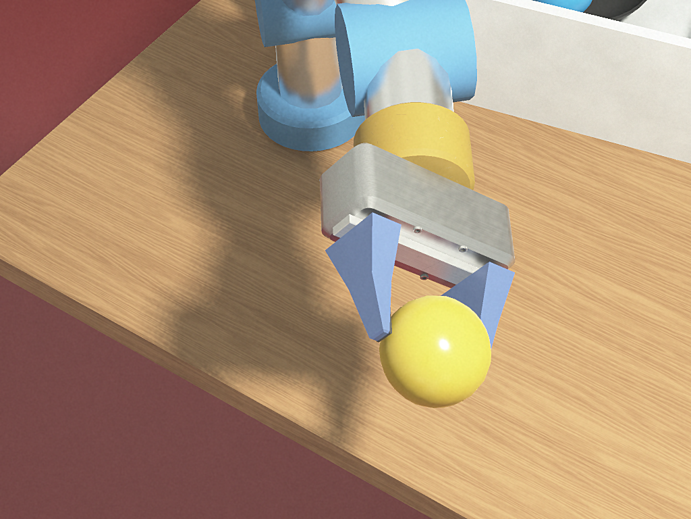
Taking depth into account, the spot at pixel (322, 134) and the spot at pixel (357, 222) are 415 millimetres apart.
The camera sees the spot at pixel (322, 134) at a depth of 1171 millimetres.
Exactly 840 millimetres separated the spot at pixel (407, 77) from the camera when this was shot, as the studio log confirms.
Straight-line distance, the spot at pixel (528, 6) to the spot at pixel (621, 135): 144 millimetres.
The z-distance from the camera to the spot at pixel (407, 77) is 840 millimetres.
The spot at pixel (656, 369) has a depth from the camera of 1031 millimetres.
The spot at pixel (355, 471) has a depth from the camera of 1005 millimetres.
